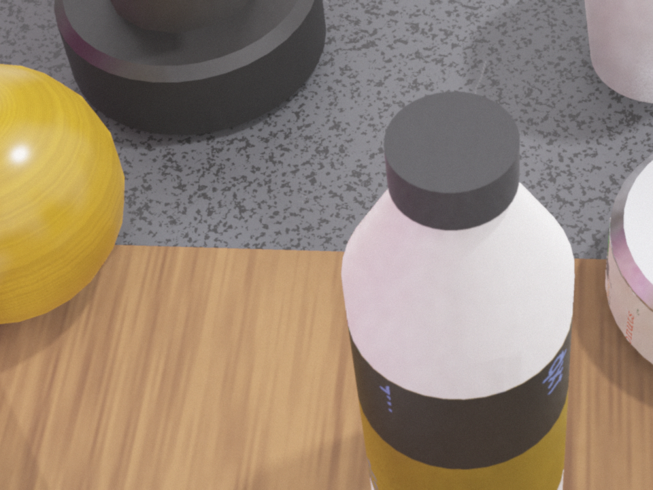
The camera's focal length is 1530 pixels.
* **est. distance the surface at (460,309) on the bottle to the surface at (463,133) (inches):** 1.6
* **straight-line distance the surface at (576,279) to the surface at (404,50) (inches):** 4.8
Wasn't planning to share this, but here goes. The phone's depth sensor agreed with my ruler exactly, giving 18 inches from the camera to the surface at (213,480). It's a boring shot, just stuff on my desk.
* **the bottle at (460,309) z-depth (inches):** 13.6
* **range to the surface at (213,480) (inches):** 18
